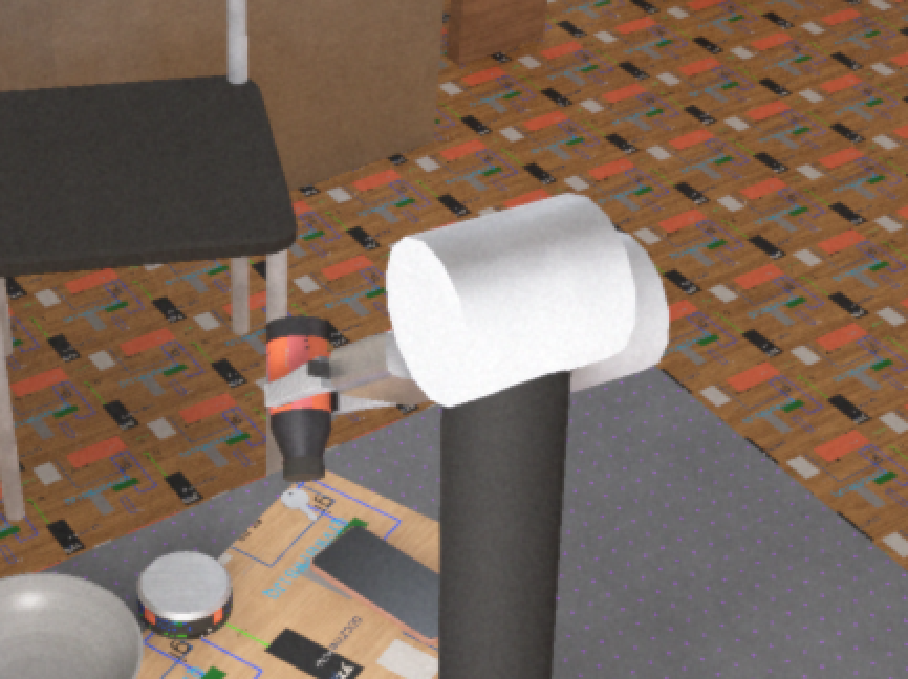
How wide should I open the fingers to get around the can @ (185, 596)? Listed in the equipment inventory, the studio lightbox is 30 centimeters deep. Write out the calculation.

Distance from the camera ≈ 158.5 cm
Edge pixels: (139, 596), (231, 596)
Size in pixels = 231 − 139 = 92 px
Focal length ≈ 1790 px
Physical size = distance from the camera × size in pixels / focal length = 158.5 × 92 / 1790 = 8.1 cm
